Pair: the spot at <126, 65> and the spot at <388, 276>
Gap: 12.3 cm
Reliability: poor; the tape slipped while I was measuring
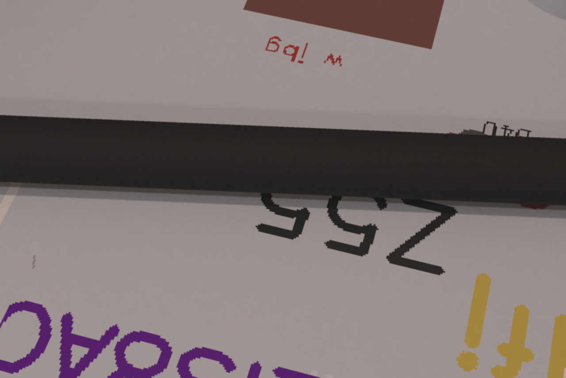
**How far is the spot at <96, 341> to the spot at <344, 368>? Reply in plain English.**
The distance from the spot at <96, 341> to the spot at <344, 368> is 8.4 cm.

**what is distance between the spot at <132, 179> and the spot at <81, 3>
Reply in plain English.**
A string stretched from the spot at <132, 179> to the spot at <81, 3> would measure 10.9 cm.

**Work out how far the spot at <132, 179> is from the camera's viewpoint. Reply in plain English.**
Seen from the camera, the spot at <132, 179> lies at a depth of 36.2 cm.

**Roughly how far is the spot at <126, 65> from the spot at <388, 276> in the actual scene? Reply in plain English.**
The distance from the spot at <126, 65> to the spot at <388, 276> is 14.2 cm.

